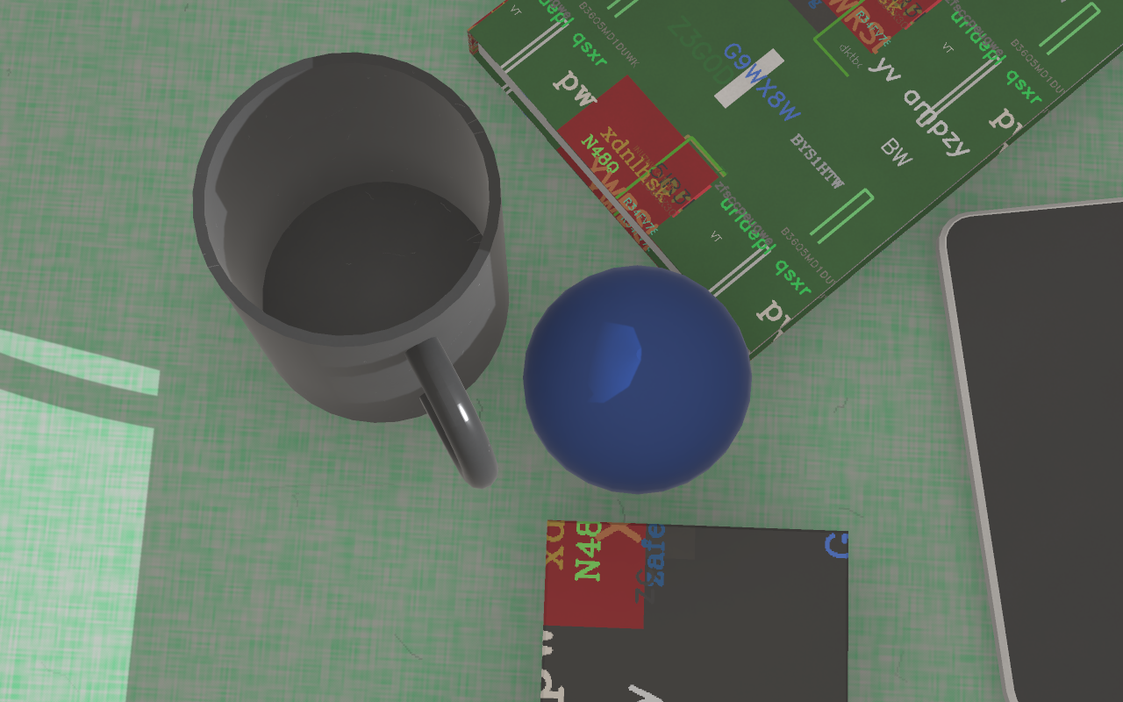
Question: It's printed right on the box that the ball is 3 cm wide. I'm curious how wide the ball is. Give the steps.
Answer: Physical size = 3.0 cm (given)
No estimate is needed, so the answer is 3.0 cm.
